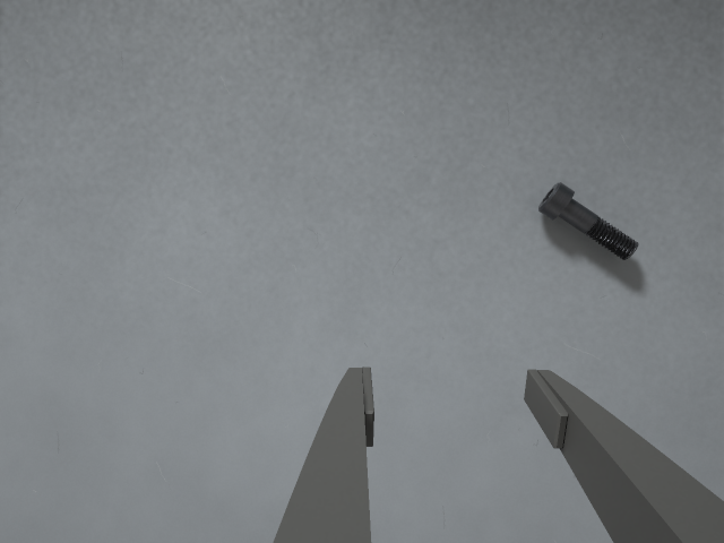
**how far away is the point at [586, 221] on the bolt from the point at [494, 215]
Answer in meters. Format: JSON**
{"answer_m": 0.039}

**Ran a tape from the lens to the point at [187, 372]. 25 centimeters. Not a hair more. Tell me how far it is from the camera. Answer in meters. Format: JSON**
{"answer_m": 0.25}

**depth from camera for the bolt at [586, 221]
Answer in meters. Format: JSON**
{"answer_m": 0.226}

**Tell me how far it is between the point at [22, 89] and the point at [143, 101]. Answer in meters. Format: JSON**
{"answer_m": 0.062}

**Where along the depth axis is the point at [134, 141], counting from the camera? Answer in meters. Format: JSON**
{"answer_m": 0.254}

